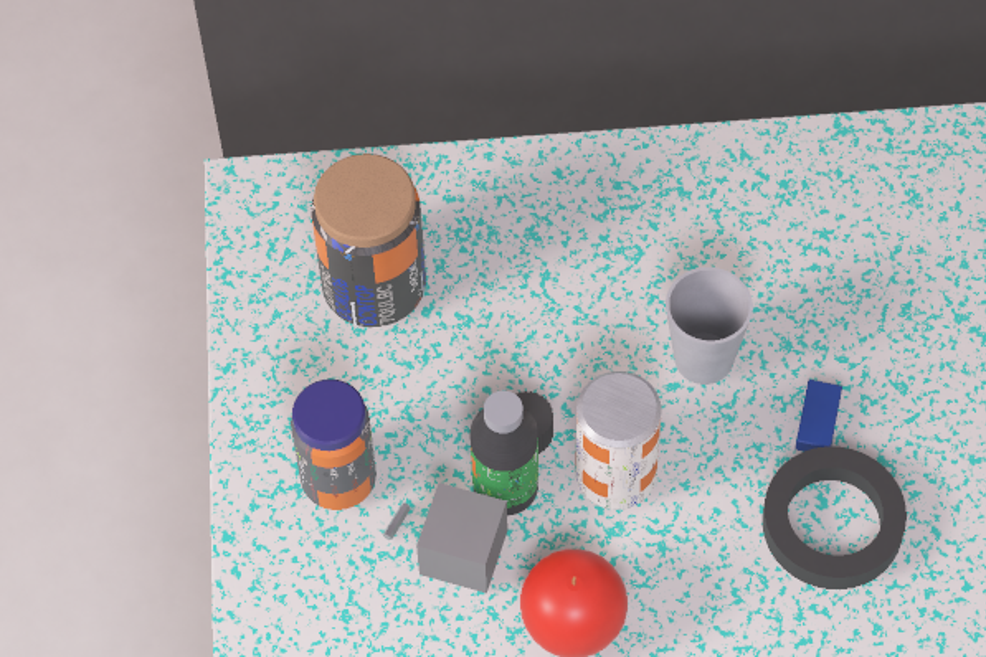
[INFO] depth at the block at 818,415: 222 cm
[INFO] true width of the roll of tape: 11 cm
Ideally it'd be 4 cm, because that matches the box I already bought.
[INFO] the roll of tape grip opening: 11 cm
